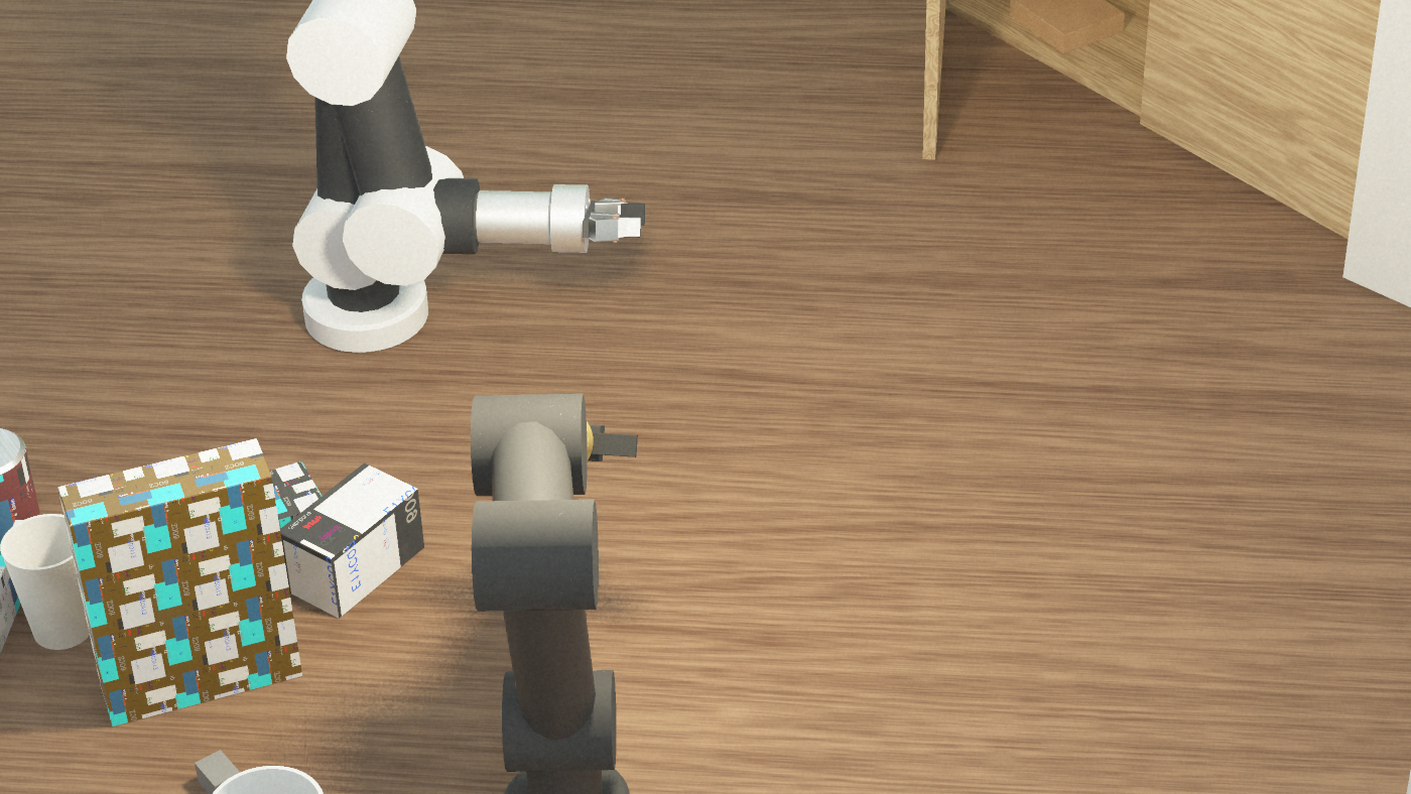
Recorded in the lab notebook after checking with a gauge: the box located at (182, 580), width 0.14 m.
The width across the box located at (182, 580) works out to 0.14 m.
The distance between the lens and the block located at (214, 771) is 1.98 m.
